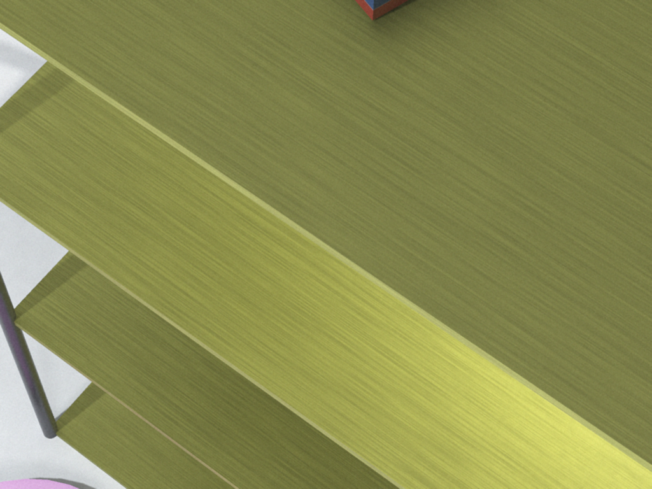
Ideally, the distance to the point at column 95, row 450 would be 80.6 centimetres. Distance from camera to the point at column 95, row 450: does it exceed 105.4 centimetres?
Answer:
Yes
